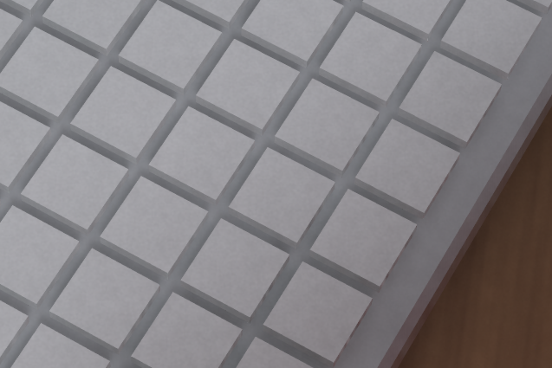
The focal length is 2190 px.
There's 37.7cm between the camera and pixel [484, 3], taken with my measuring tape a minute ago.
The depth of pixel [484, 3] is 37.7cm.
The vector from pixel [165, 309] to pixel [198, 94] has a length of 4cm.
